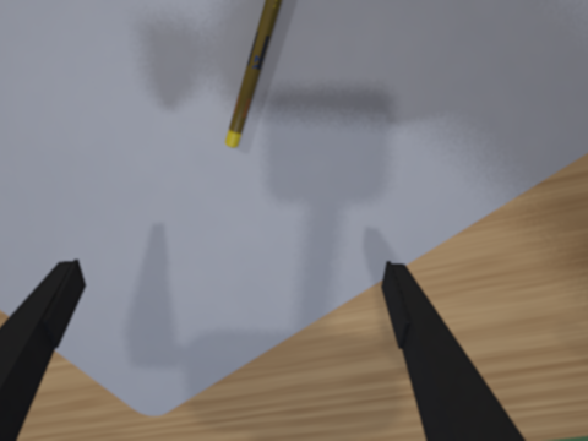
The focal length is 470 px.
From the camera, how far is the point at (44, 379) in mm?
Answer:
345 mm.
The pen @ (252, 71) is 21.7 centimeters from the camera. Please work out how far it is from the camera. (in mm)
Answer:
217 mm.
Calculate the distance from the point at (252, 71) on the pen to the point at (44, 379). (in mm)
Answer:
273 mm.
